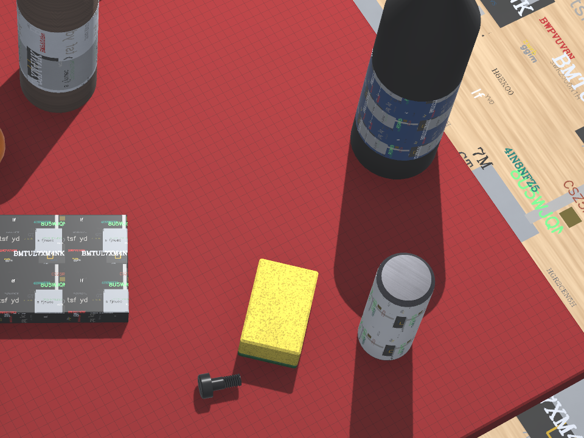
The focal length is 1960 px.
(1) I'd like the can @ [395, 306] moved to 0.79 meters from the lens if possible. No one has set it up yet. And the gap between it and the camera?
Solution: 1.74 meters
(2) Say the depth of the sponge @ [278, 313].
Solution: 1.82 meters
